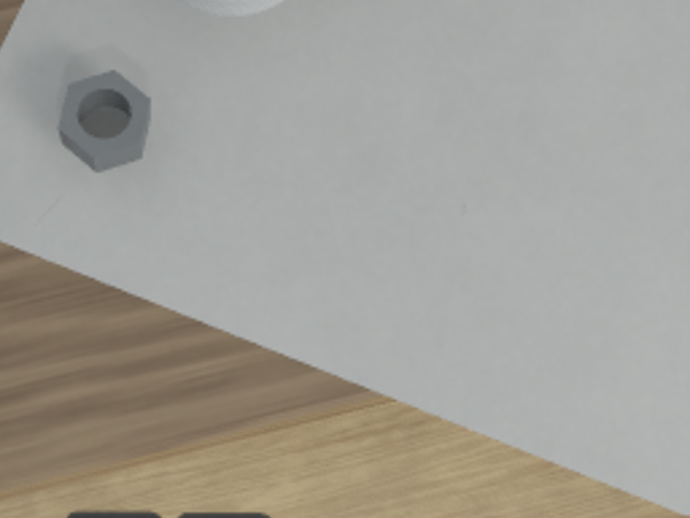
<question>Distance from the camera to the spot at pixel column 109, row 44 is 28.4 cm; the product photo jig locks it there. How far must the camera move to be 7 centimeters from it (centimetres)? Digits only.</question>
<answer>21.4</answer>
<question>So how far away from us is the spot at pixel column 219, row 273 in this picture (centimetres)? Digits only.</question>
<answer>27.2</answer>
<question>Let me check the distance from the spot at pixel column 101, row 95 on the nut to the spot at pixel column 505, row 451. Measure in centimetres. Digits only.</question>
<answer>69.7</answer>
